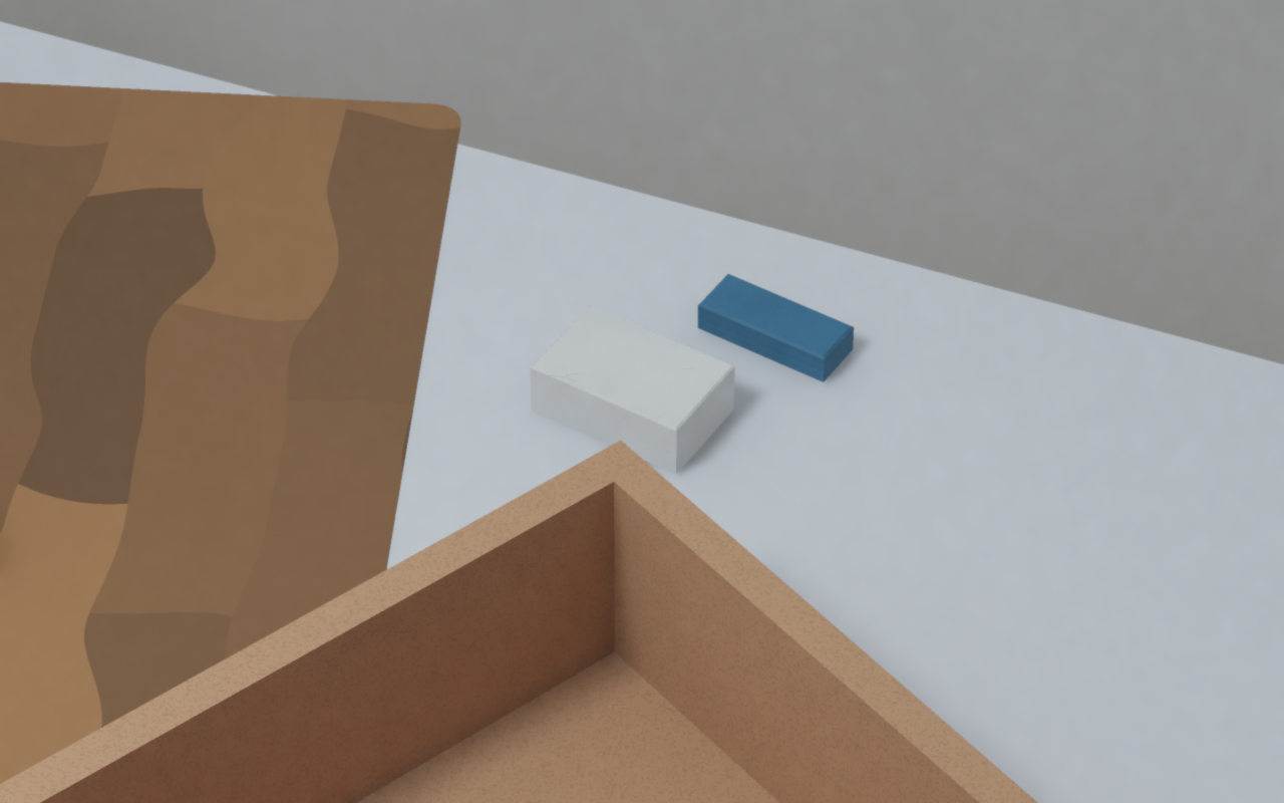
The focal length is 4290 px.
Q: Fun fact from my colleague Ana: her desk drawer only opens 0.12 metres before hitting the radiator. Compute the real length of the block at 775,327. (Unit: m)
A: Maybe 0.05 metres.
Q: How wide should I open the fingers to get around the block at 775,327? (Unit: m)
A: Maybe 0.02 metres.
